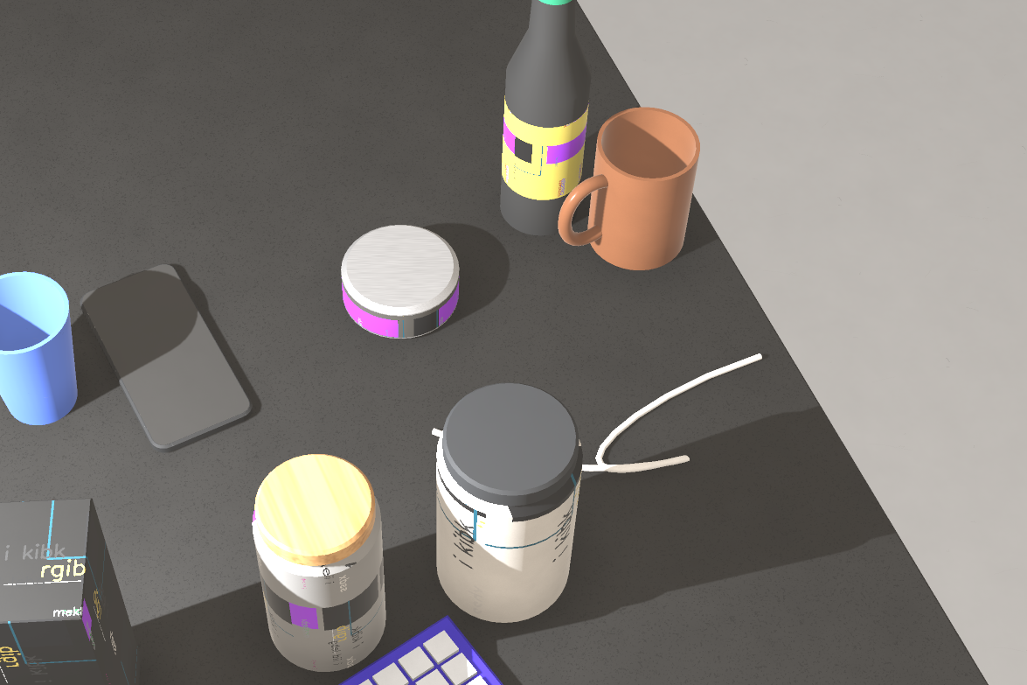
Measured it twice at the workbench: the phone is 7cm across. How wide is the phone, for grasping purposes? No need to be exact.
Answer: 7cm
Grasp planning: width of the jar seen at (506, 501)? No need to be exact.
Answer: 8cm
